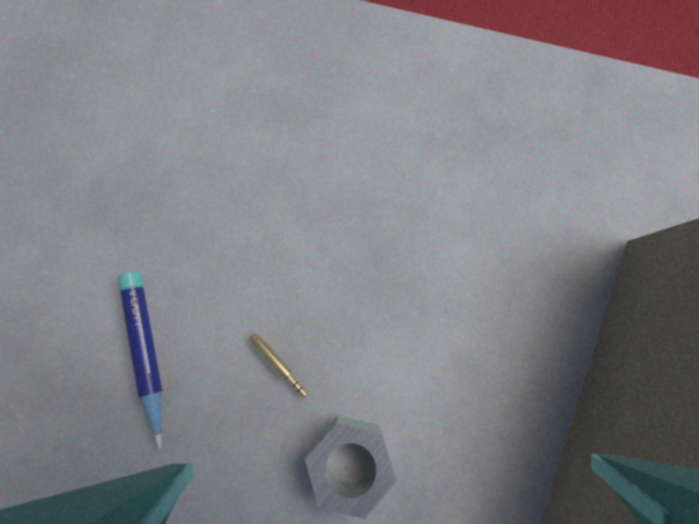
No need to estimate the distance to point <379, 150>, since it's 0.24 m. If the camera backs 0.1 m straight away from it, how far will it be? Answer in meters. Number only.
0.34
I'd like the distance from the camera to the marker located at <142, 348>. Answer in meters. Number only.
0.208
